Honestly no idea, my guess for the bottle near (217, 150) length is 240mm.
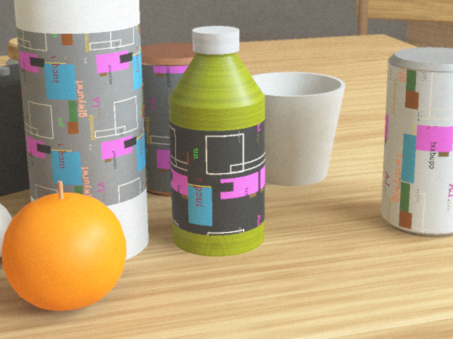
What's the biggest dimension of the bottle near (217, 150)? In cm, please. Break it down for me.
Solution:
Depth ~ 54.0 cm
Endpoints: (214, 26), (220, 255)
Size in pixels = sqrt((220 - 214)**2 + (255 - 26)**2) = 229 px
Focal length ~ 830 px
Real size = depth * size in pixels / focal length = 54.0 * 229 / 830 = 14.9 cm
